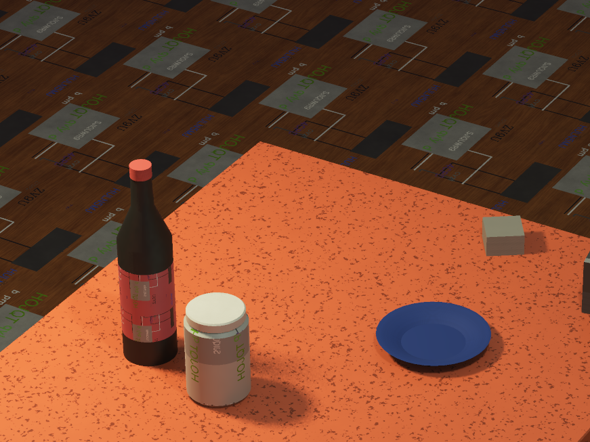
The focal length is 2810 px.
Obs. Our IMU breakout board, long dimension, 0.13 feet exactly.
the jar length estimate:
0.5 feet
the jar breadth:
0.3 feet
